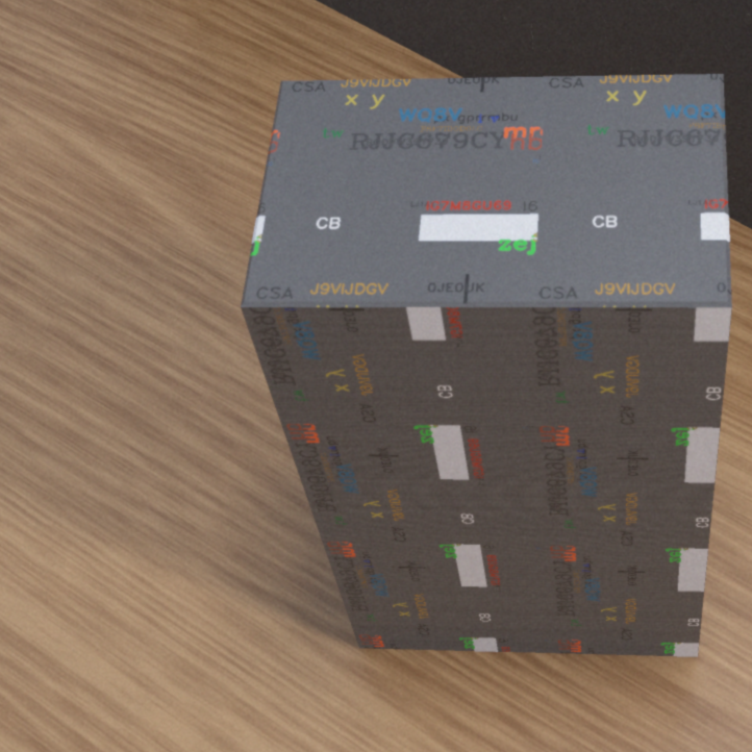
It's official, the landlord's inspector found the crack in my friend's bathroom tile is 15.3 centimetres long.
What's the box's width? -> 9.5 centimetres.
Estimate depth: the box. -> 31.2 centimetres.
